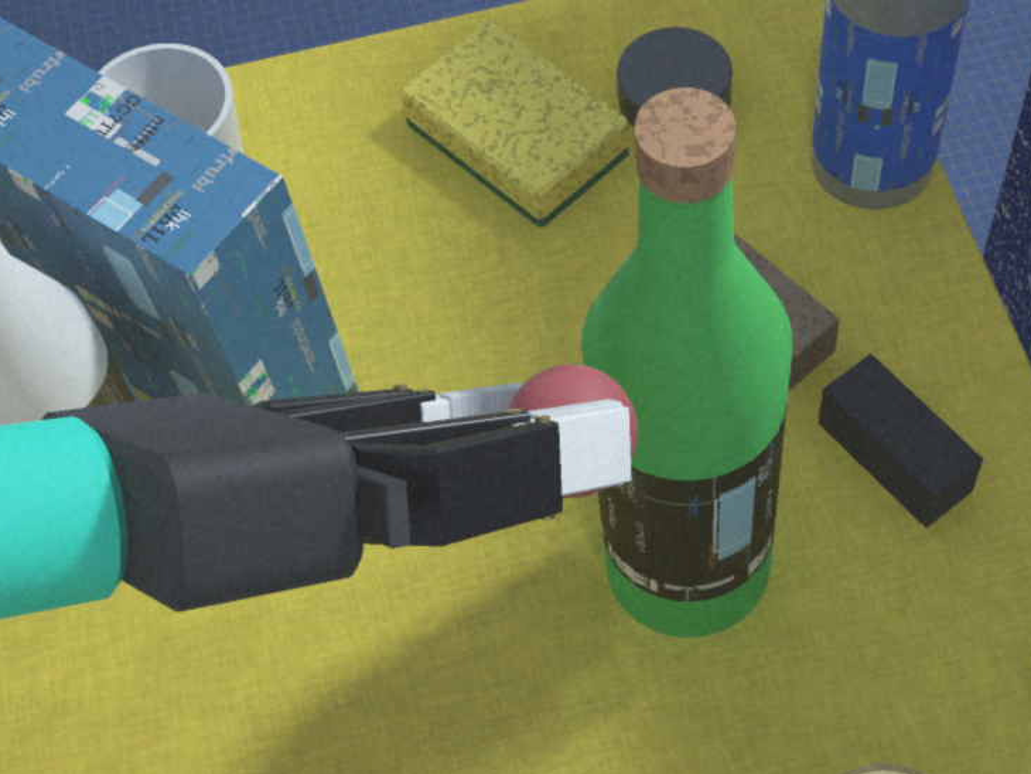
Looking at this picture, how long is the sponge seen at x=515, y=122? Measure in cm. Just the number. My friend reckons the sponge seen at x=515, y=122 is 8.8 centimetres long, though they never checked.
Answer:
10.7
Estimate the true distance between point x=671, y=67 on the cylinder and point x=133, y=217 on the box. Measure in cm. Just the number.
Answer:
32.7
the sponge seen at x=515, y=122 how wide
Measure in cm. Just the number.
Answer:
7.1
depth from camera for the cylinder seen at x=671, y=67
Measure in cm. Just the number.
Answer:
85.9
